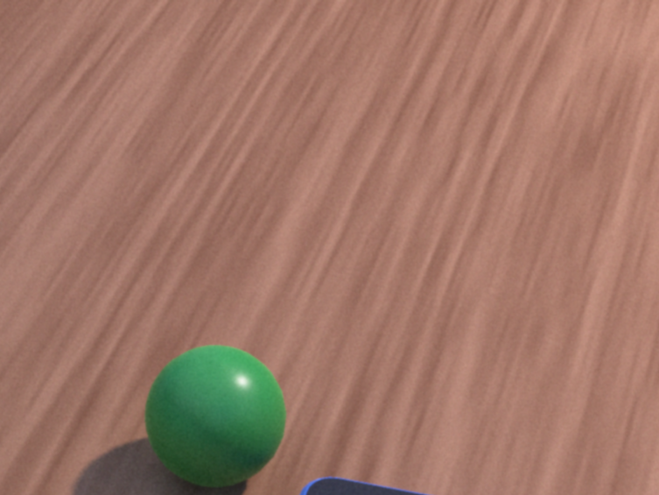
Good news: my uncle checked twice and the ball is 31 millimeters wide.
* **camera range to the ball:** 424 millimeters
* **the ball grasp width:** 31 millimeters
